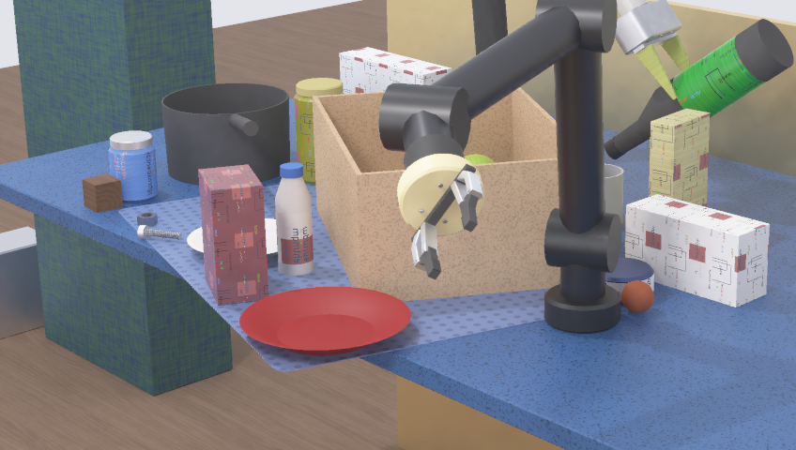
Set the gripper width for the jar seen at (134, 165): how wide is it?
0.07 meters
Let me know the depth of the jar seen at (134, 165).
2.53 meters
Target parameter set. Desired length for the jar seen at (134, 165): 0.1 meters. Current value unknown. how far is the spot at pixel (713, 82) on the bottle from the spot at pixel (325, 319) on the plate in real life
0.66 meters
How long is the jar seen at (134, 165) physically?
0.11 meters
